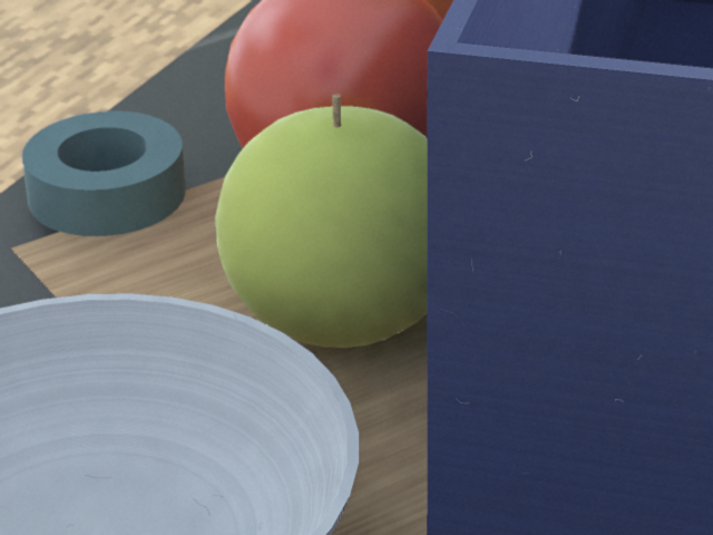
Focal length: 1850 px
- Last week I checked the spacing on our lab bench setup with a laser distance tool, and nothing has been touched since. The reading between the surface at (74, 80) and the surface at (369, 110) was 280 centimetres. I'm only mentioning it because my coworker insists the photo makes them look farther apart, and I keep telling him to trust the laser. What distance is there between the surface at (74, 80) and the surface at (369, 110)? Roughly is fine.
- 280 centimetres
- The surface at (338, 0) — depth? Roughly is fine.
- 77 centimetres from the camera.
